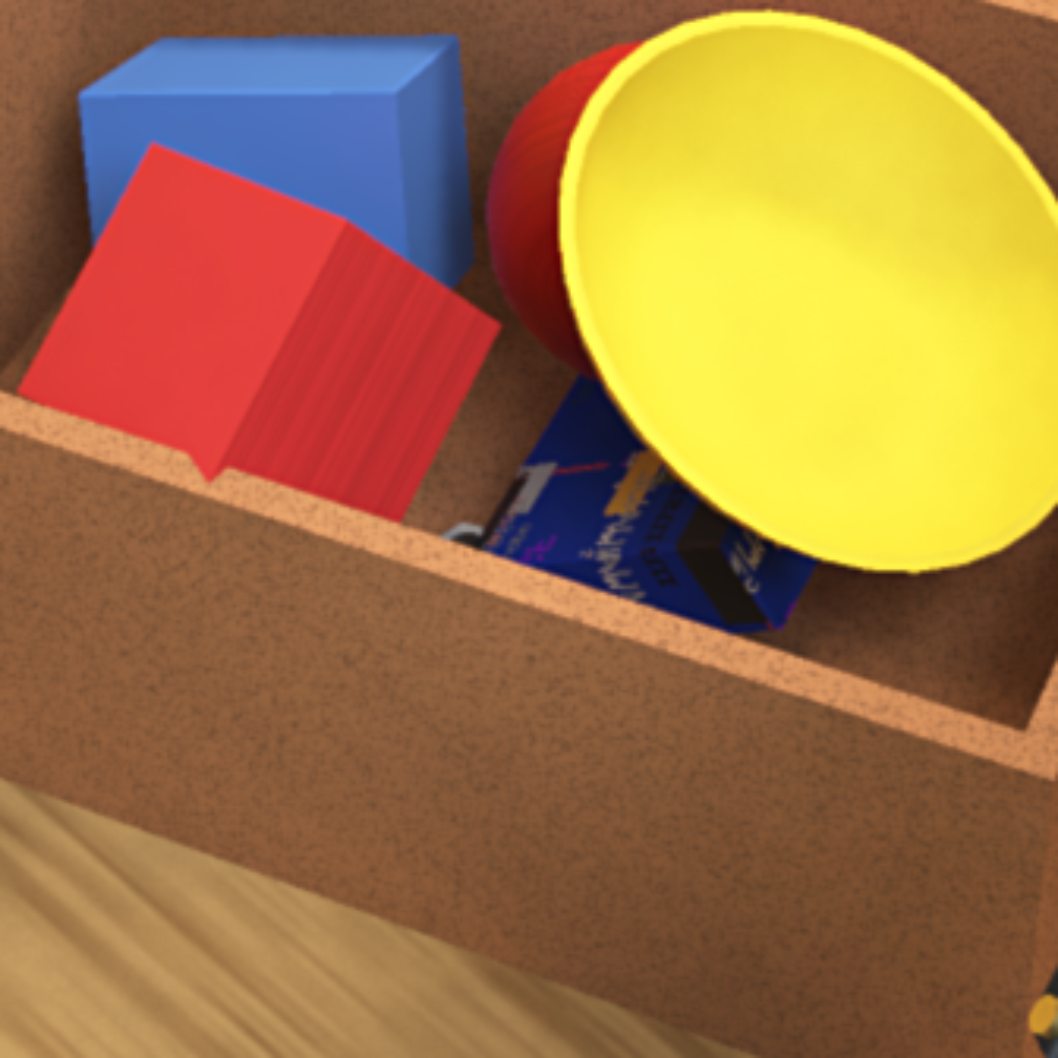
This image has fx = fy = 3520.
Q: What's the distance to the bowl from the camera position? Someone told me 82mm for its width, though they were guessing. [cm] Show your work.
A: True size ~ 12.2 cm
Edges: (610, 75), (1047, 511)
Size in pixels = sqrt((1047 - 610)**2 + (511 - 75)**2) = 617 px
Depth = focal length * true size / size in pixels = 3520 * 12.2 / 617 = 69.6 cm
